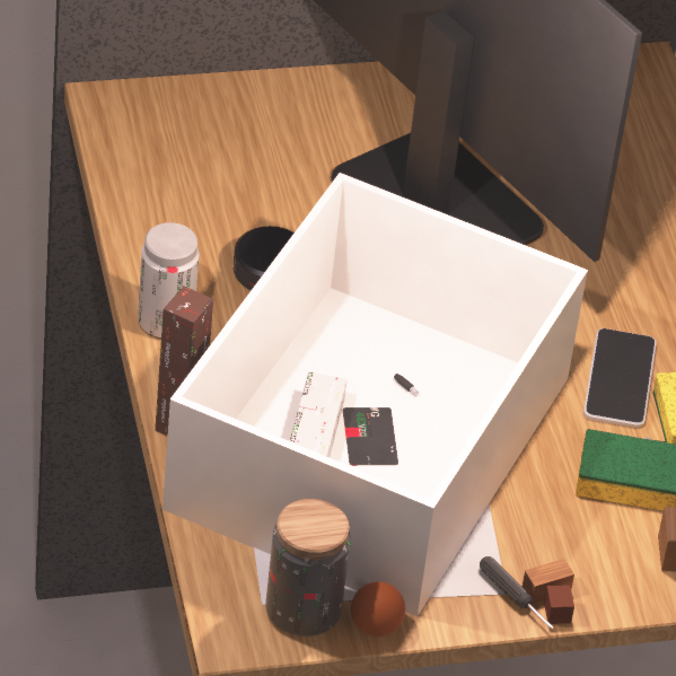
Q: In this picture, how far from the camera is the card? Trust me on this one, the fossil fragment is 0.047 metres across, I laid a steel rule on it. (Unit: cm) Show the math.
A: Actual span ≈ 5.2 cm
Opposite edges: (347, 439), (394, 433)
Apparent span = √((394 - 347)² + (439 - 433)²) = 47 px
Focal length ≈ 3600 px
Depth = focal length × actual span / apparent span = 3600 × 5.2 / 47 = 398.3 cm
